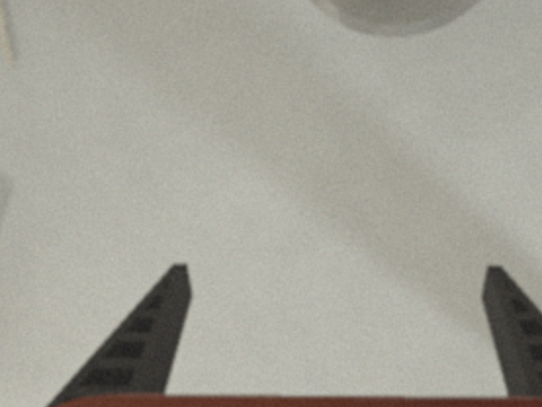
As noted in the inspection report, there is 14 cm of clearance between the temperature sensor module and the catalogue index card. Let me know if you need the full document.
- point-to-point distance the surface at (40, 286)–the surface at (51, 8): 17 cm
